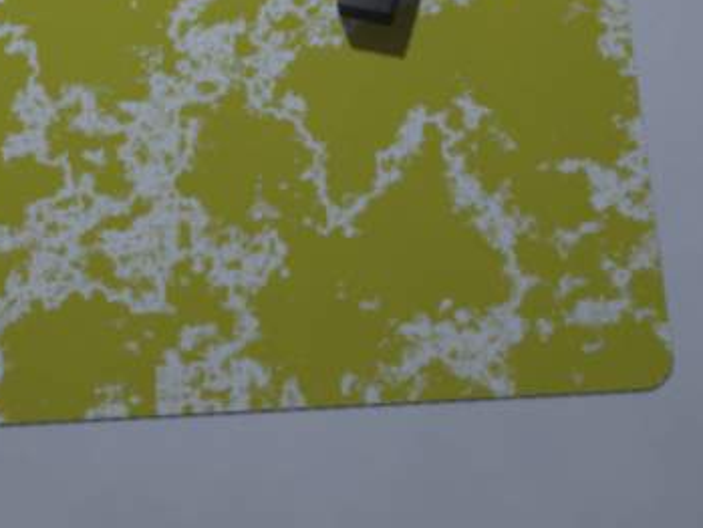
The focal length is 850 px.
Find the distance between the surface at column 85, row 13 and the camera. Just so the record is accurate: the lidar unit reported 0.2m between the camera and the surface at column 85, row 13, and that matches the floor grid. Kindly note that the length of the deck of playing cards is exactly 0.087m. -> 0.2m
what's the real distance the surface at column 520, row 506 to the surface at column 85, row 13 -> 0.147m
